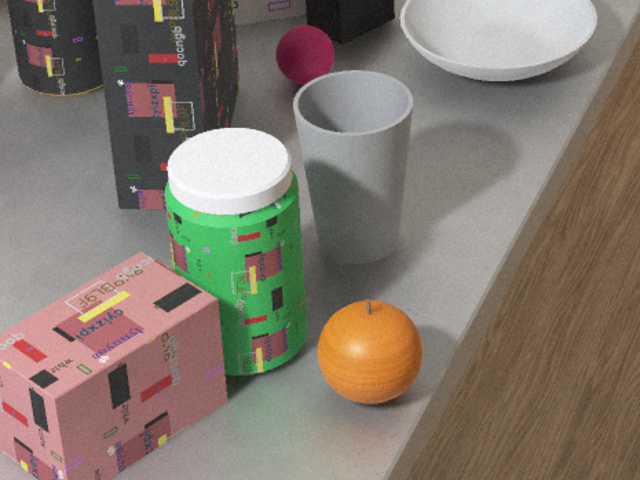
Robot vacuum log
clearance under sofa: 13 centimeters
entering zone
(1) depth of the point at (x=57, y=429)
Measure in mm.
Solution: 1127
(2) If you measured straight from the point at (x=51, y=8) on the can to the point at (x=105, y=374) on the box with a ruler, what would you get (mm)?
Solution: 405
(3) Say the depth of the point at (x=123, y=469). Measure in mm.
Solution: 1178
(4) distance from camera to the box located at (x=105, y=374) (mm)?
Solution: 1133
